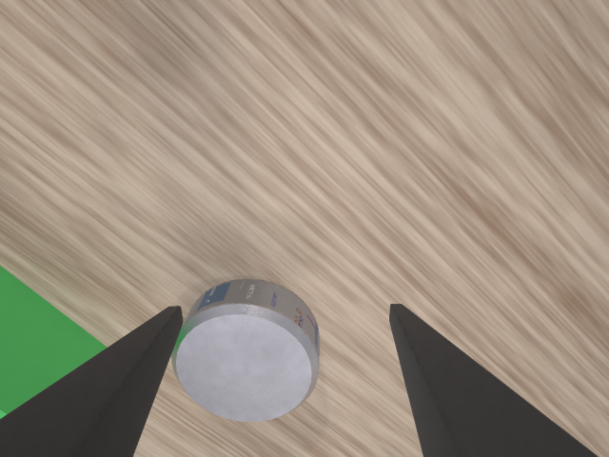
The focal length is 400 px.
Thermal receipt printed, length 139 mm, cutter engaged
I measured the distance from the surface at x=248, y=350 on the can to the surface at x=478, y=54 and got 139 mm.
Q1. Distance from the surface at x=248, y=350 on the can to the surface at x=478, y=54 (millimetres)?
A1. 139

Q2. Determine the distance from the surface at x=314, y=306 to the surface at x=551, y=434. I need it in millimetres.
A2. 123

